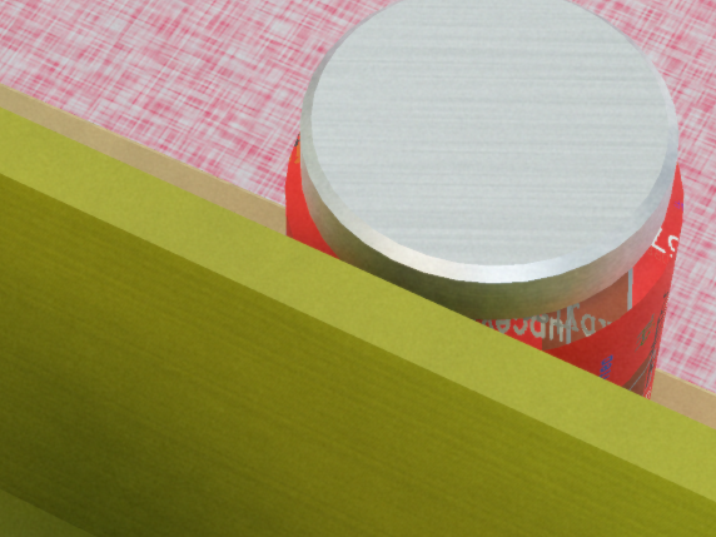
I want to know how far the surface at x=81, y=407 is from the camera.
489 mm
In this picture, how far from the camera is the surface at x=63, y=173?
437 mm
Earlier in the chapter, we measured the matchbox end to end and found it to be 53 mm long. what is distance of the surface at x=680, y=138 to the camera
1670 mm
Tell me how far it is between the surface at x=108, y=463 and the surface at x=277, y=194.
1144 mm
